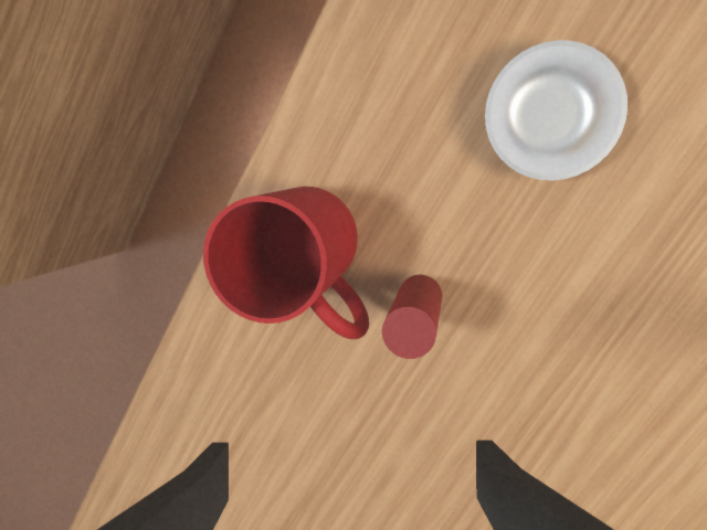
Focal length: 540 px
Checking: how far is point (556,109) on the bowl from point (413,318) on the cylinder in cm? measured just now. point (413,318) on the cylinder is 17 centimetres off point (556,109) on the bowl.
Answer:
17 centimetres
